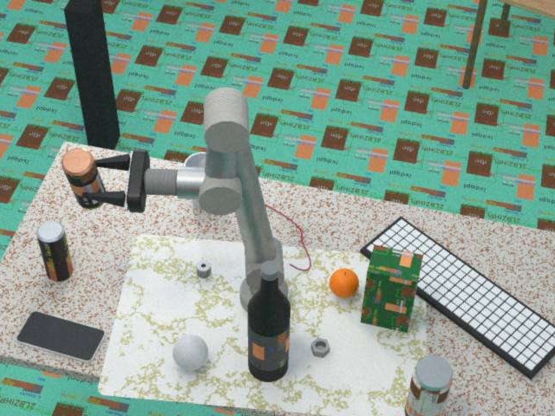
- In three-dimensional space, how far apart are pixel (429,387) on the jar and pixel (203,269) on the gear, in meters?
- Roughly 0.55m.
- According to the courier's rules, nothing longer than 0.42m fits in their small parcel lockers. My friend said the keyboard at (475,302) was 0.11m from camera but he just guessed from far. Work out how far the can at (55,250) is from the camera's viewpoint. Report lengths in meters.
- Roughly 1.97m.
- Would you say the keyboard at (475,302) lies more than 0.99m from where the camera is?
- Yep.
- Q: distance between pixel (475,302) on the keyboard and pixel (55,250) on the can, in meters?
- Roughly 0.83m.
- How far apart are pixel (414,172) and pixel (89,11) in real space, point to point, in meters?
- Roughly 1.23m.
